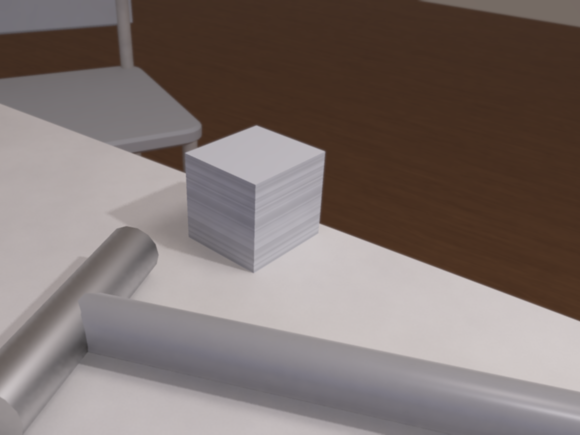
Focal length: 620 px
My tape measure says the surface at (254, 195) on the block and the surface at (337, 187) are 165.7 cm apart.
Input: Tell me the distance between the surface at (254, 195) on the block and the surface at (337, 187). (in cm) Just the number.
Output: 165.7
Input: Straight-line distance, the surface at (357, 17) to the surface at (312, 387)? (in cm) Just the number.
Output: 406.1
